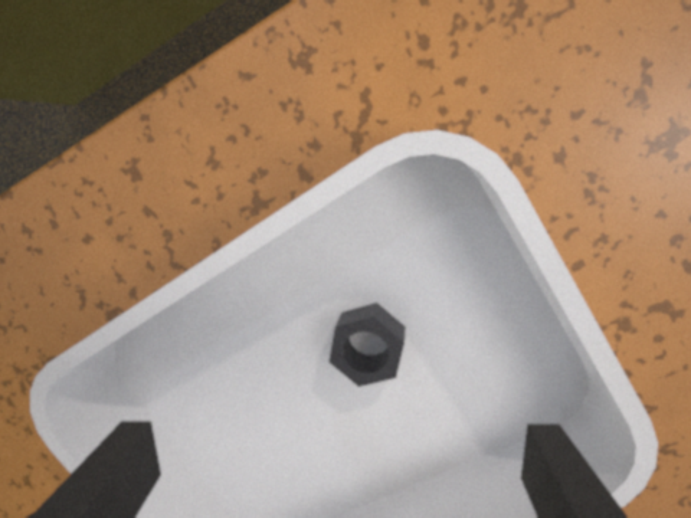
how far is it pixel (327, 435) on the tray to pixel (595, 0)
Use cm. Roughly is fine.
Close to 23 centimetres.

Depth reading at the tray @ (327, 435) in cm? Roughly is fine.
Approximately 23 centimetres.

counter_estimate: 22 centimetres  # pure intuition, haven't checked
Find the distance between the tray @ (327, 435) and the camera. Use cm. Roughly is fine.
The tray @ (327, 435) sits about 23 centimetres away.

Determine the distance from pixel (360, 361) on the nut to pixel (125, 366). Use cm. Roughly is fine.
Somewhere around 13 centimetres.

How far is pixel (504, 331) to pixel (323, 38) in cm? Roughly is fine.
Just about 15 centimetres.

